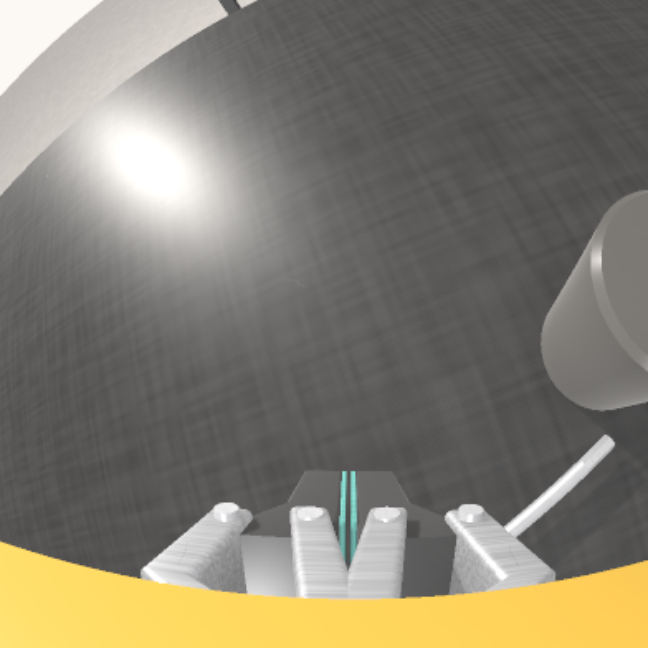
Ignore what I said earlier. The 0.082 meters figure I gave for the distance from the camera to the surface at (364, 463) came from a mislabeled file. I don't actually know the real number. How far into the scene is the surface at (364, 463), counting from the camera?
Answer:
0.113 meters
